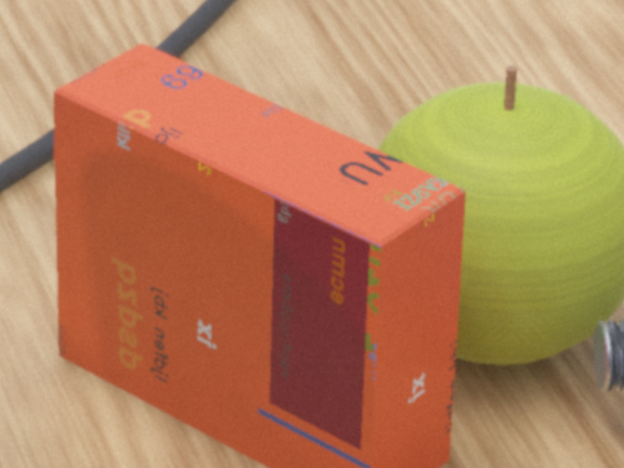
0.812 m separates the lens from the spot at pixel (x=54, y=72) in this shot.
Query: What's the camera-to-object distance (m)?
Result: 0.812 m
